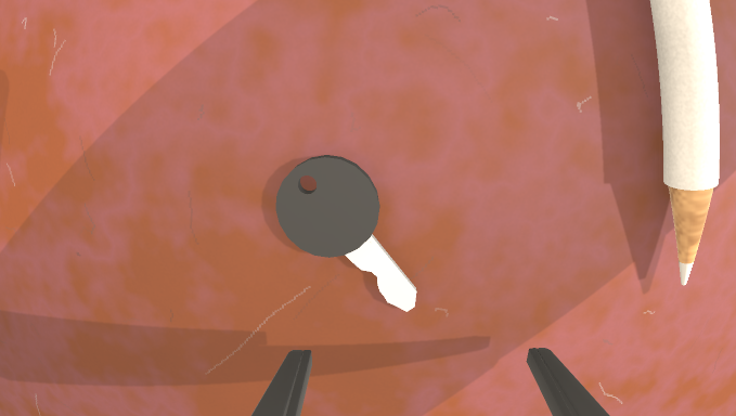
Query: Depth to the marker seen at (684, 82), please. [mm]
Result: approx. 72mm
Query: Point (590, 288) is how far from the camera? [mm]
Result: approx. 99mm
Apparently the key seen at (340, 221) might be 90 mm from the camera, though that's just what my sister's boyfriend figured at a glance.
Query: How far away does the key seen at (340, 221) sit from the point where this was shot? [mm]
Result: approx. 93mm
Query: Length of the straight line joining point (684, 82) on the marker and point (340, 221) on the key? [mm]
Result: approx. 79mm
